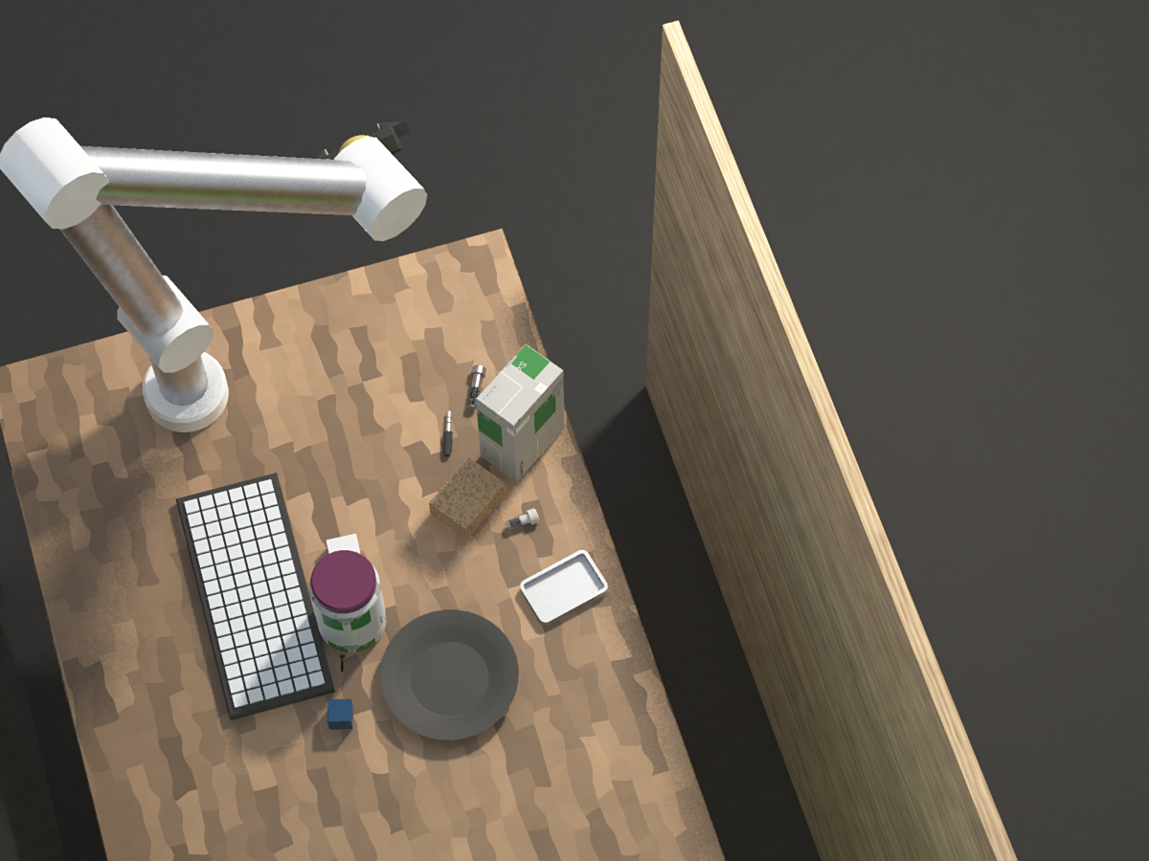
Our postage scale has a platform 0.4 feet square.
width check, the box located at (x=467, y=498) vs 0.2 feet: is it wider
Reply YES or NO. YES
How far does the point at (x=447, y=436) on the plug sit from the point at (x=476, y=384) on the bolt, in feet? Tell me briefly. ~0.3 feet
